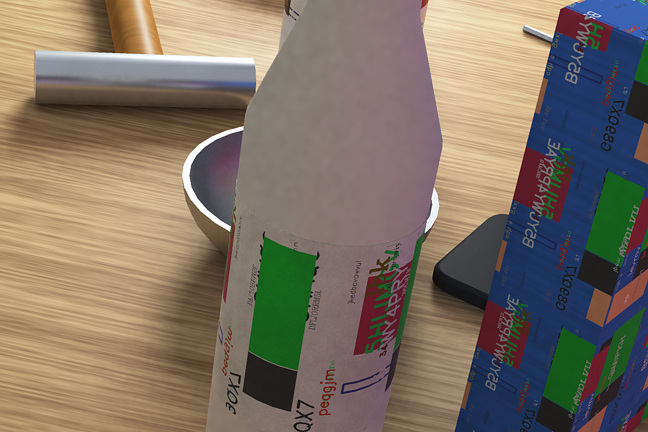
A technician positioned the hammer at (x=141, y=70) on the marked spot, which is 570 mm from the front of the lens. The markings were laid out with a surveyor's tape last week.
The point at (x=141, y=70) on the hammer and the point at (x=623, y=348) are 262 mm apart.
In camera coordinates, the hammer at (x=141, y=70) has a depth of 570 mm.
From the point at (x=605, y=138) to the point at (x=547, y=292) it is 51 mm.
